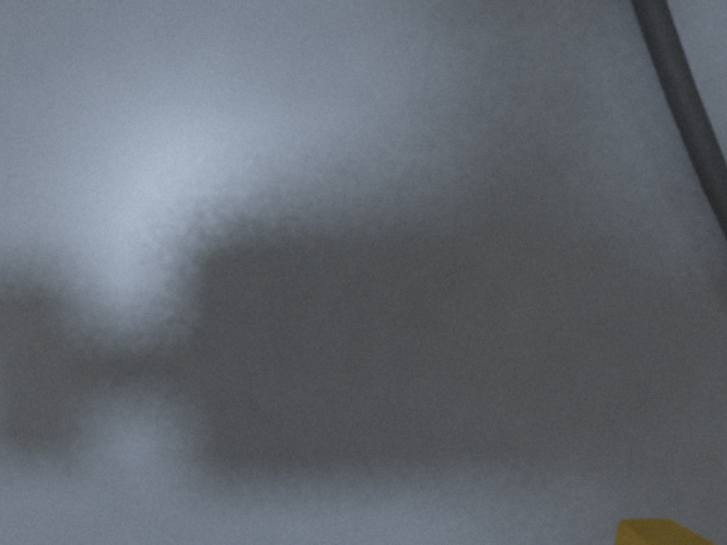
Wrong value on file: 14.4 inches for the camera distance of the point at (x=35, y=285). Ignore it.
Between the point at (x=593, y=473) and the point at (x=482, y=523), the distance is 1 inch.
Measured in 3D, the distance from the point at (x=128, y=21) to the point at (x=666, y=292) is 4.2 inches.
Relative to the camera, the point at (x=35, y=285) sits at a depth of 5.3 inches.
